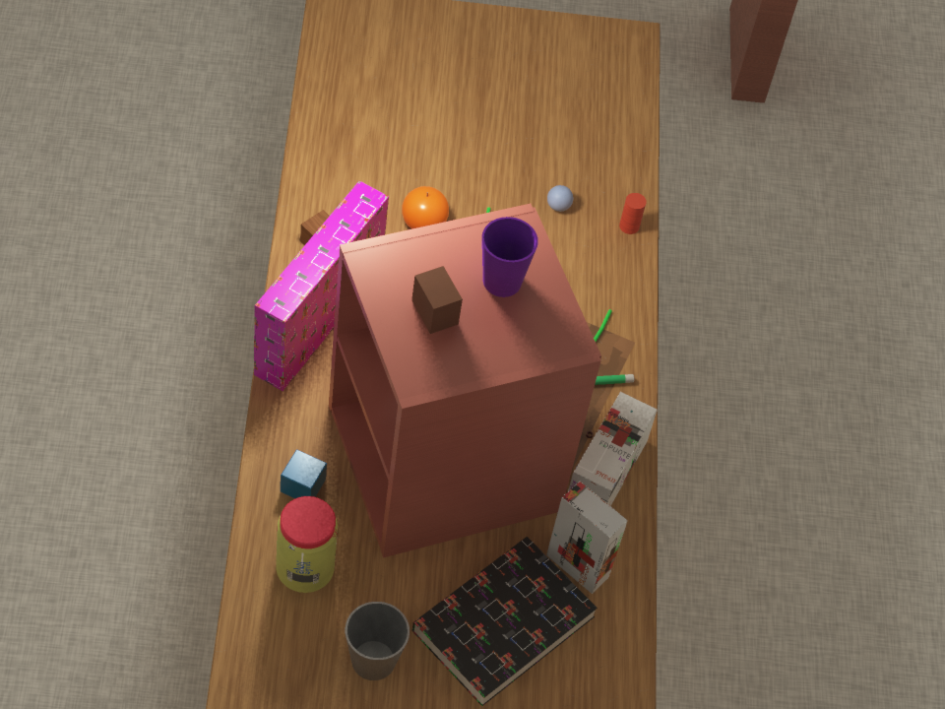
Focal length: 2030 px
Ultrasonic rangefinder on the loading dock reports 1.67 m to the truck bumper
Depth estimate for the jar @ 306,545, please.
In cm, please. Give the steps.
Real size ≈ 8.2 cm
Opposite edges: (276, 543), (335, 545)
Apparent size = √((335 - 276)² + (545 - 543)²) = 59 px
Depth = focal length · real size / apparent size = 2030 · 8.2 / 59 = 282.1 cm
